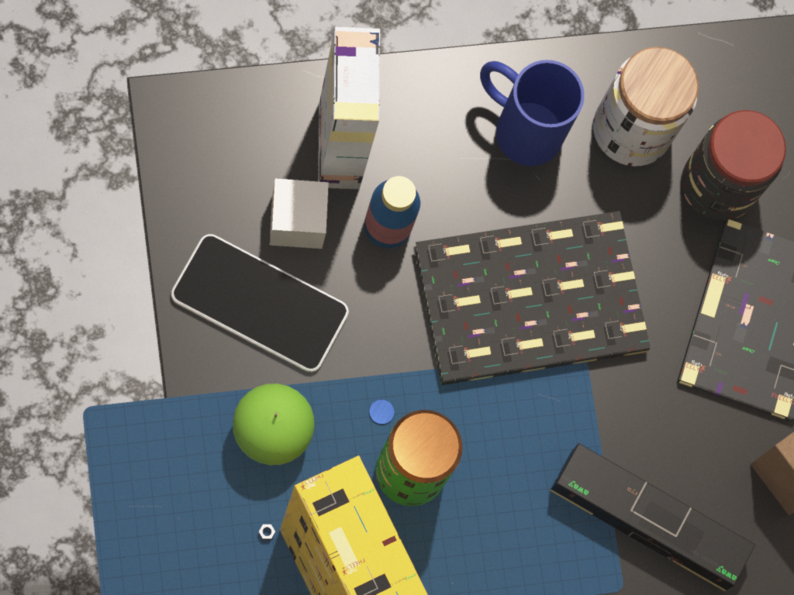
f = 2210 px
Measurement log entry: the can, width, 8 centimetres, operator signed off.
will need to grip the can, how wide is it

8 centimetres

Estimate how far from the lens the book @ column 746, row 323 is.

263 centimetres

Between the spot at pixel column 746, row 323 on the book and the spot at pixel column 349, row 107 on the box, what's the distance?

57 centimetres

